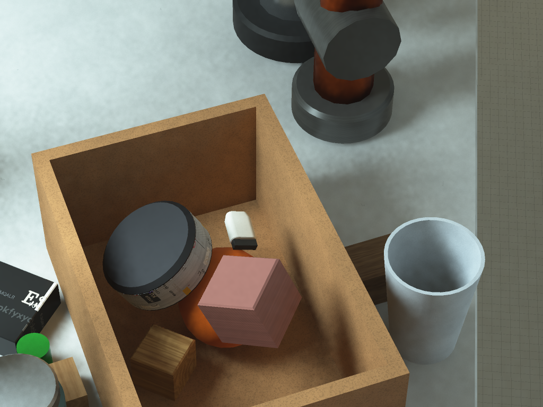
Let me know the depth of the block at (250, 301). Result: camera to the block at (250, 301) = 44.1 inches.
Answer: The distance between the lens and the block at (250, 301) is 44.1 inches.
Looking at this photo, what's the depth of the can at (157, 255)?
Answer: The z-distance from the camera to the can at (157, 255) is 46.7 inches.
